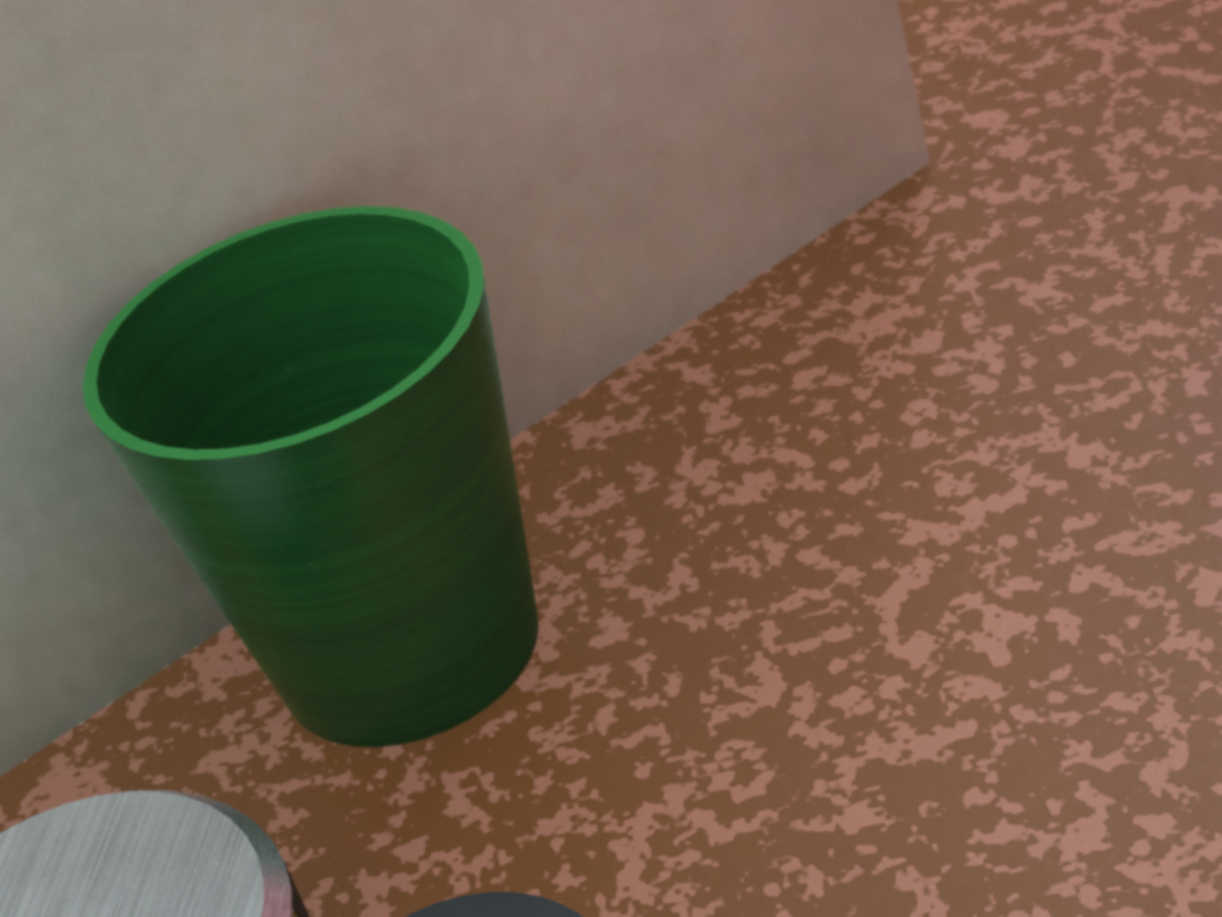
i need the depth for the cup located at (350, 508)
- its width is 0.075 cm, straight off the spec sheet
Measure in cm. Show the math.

0.075 cm can't be right, so I'll go by the picture.
Physical size ~ 7.5 cm
Opposite edges: (199, 576), (499, 372)
Apparent size = sqrt((499 - 199)**2 + (576 - 372)**2) = 363 px
Focal length ~ 2500 px
Depth = focal length * physical size / apparent size = 2500 * 7.5 / 363 = 51.7 cm
